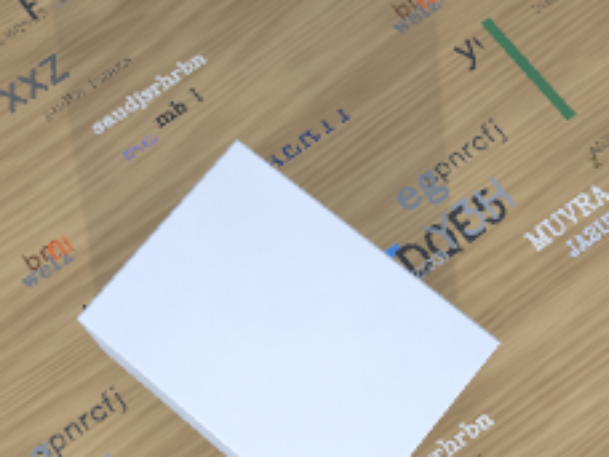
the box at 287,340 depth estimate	25 cm
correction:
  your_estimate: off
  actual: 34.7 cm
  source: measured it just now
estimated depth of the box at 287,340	34.7 cm
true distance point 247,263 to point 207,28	15.4 cm
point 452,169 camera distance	44.4 cm
